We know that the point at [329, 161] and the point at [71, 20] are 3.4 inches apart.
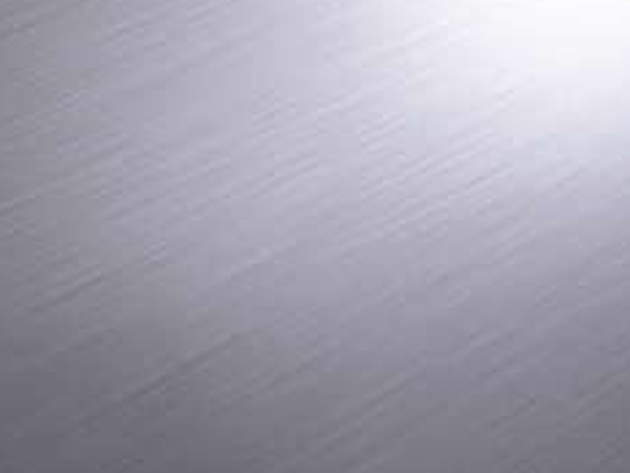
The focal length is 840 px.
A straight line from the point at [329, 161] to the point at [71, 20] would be 3.4 inches long.
